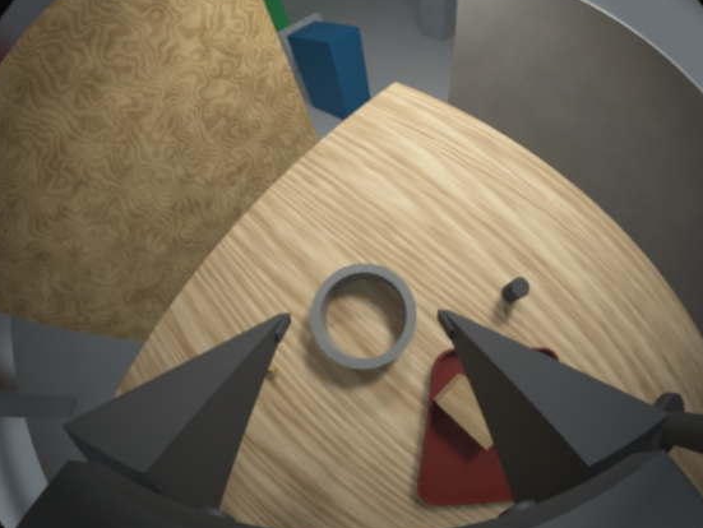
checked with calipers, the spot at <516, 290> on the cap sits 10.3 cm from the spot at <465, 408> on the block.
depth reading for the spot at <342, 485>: 18.6 cm
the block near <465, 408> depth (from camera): 17.5 cm
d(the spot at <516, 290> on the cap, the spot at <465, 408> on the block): 10.3 cm
